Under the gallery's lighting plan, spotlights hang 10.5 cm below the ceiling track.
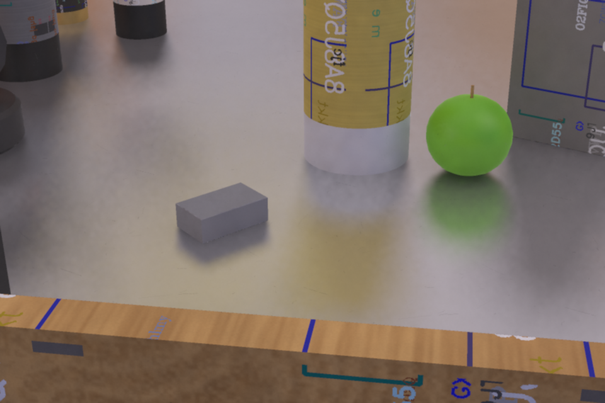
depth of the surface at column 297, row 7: 125.3 cm
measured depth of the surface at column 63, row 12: 117.6 cm
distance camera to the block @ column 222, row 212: 67.7 cm
